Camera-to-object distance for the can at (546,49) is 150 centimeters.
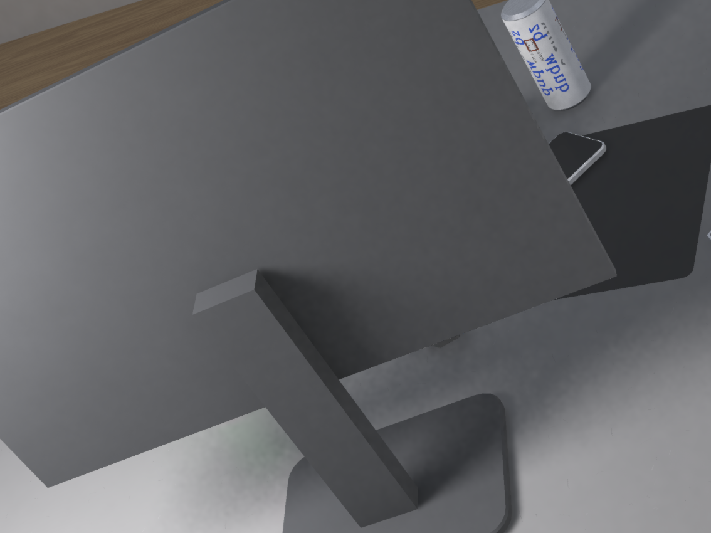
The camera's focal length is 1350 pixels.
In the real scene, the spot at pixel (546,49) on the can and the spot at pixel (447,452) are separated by 51.3 centimeters, point to point.
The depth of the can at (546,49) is 150 centimeters.
